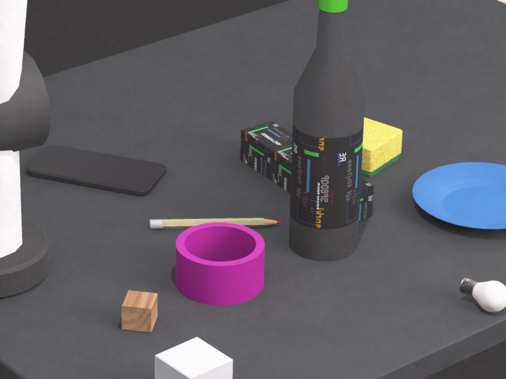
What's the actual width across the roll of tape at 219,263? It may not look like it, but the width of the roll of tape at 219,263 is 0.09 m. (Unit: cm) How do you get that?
Actual size = 9.0 cm (from the question)
There's nothing to calculate: the width is 9.0 cm.
